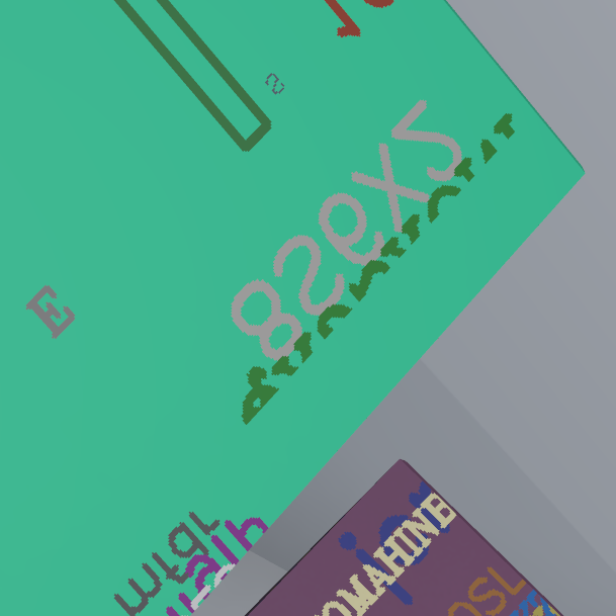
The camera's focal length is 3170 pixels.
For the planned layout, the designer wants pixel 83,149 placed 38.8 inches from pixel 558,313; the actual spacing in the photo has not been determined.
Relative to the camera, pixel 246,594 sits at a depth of 24.8 inches.
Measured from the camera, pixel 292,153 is 16.6 inches away.
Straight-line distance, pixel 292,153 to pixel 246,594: 8.8 inches.
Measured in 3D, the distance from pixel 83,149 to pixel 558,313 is 6.4 inches.
